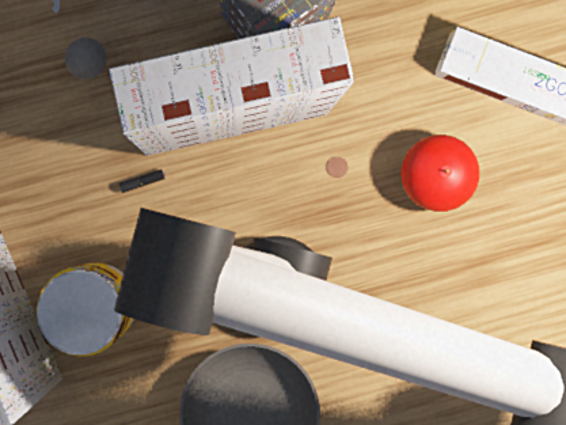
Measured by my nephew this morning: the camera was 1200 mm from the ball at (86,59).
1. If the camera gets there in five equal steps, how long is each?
240 mm
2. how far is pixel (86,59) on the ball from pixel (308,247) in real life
Approx. 267 mm
